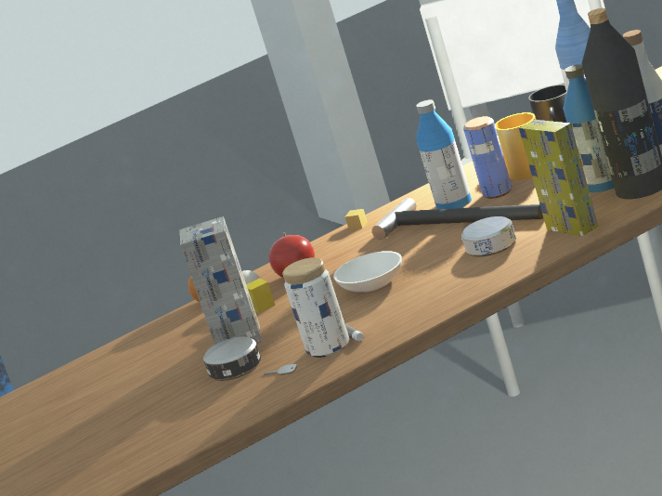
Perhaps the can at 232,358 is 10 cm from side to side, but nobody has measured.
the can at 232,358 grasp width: 8 cm
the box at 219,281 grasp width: 8 cm
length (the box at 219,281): 19 cm
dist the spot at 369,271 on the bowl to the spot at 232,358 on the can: 34 cm
